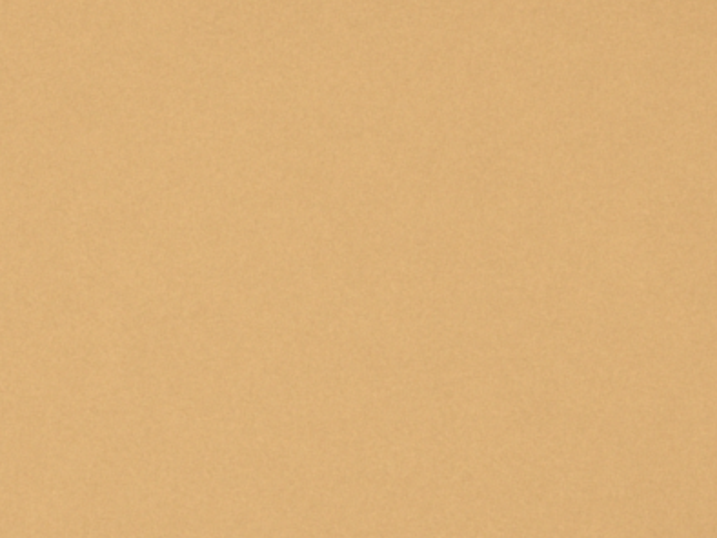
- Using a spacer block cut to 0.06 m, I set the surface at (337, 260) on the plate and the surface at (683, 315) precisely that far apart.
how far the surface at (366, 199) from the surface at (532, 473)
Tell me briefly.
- It comes to 0.059 m.
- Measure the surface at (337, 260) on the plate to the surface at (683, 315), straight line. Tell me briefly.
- It comes to 0.06 m.
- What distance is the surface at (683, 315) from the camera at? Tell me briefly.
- Depth: 0.308 m.
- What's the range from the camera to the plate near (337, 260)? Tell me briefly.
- The depth is 0.312 m.
